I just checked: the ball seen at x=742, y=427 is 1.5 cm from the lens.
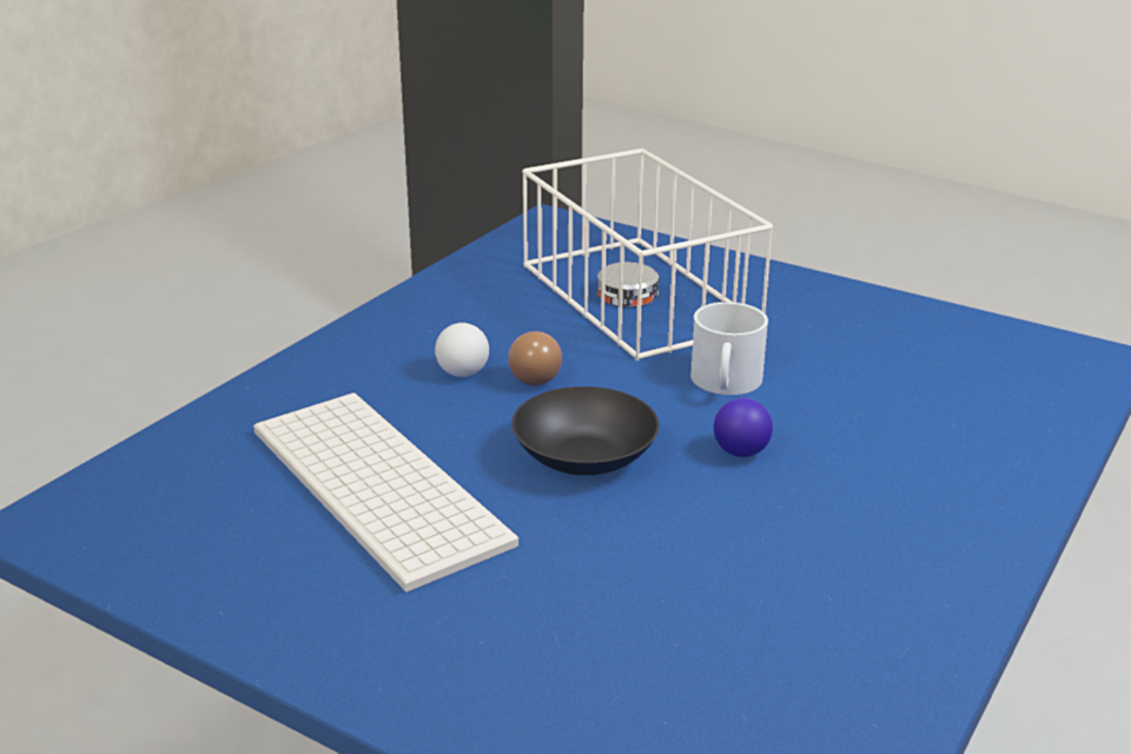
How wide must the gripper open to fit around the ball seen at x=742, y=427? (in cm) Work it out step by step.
1.5 cm can't be right, so I'll go by the picture.
Depth ≈ 145.0 cm
Opposite edges: (714, 427), (772, 427)
Apparent size = 772 - 714 = 58 px
Focal length ≈ 1310 px
Physical size = depth · apparent size / focal length = 145.0 · 58 / 1310 = 6.4 cm
